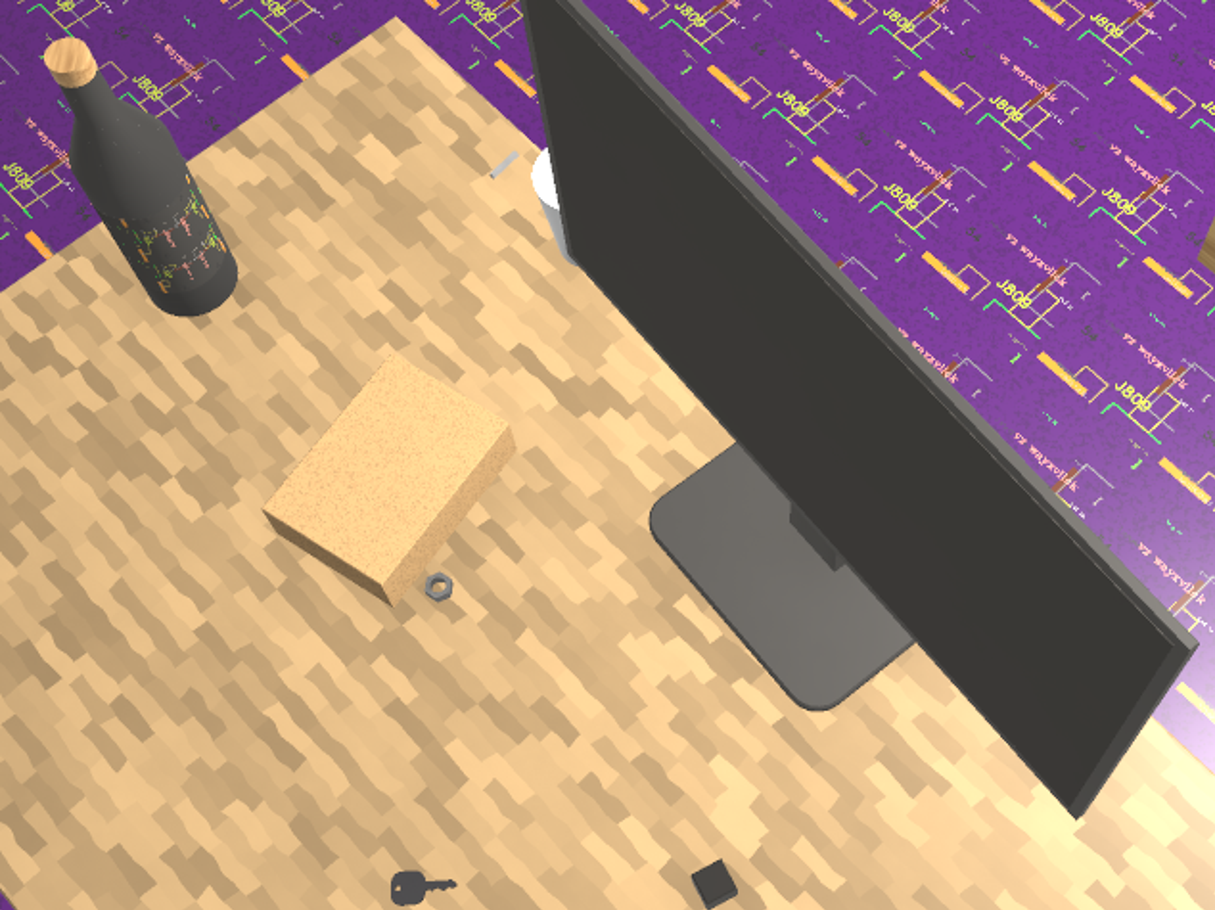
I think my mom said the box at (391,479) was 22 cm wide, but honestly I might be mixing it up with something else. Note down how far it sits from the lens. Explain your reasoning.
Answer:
Real size ≈ 16.6 cm
Endpoints: (324, 562), (456, 393)
Apparent size = √((456 − 324)² + (562 − 393)²) = 214 px
Focal length ≈ 1790 px
Distance = focal length × real size ÷ apparent size = 1790 × 16.6 ÷ 214 = 138.9 cm
